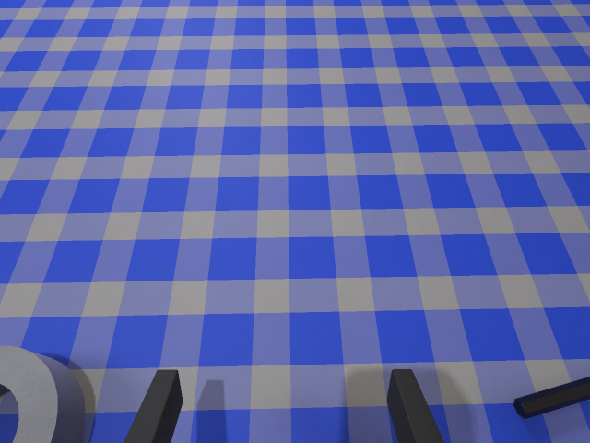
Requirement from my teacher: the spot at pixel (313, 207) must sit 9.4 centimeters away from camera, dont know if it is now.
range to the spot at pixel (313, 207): 18.8 centimeters.
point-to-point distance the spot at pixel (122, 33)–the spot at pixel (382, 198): 22.2 centimeters.
